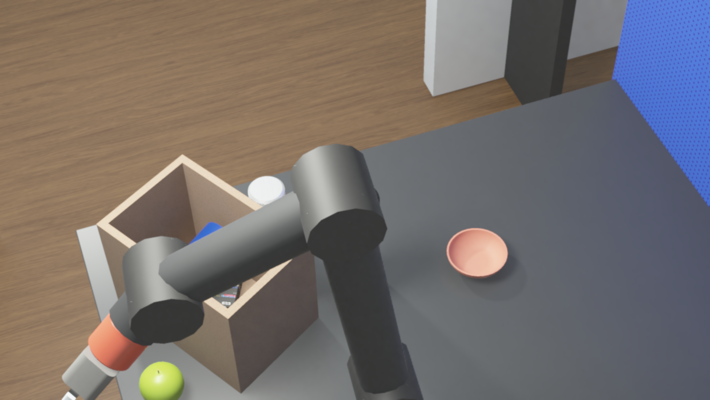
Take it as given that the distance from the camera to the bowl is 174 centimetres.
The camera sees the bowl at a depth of 174 centimetres.
